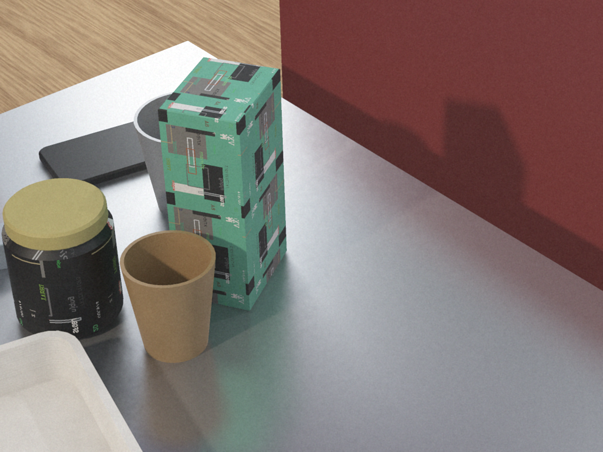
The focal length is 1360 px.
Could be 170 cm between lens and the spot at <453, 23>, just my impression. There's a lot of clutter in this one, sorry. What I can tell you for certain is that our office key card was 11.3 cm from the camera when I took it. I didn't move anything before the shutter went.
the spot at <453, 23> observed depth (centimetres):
129.9
